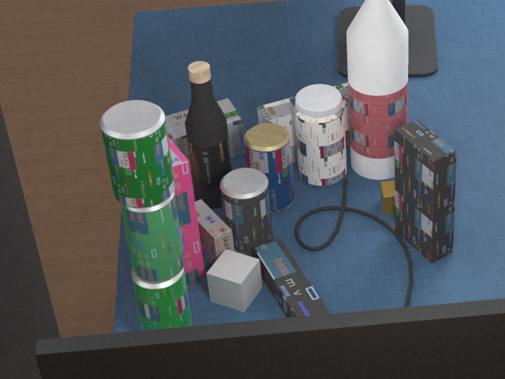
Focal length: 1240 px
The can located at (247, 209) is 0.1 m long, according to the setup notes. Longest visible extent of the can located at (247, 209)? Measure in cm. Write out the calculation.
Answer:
Physical size ≈ 10.0 cm, as given
No estimate is needed, so the answer is 10.0 cm.
